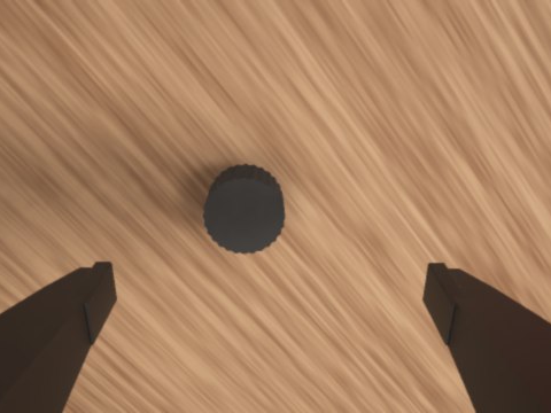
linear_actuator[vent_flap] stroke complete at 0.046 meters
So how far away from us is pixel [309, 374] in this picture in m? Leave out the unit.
0.242

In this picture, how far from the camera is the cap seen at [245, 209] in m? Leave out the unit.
0.188

